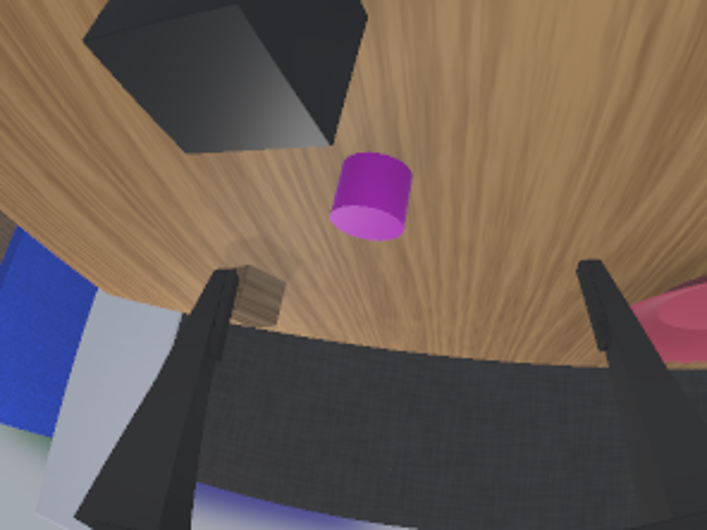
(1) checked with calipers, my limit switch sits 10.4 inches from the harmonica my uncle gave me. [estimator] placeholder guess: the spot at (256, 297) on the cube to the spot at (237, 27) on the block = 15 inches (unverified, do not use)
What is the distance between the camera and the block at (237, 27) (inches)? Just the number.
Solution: 3.8
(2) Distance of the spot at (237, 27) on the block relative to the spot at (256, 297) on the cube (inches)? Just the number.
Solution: 11
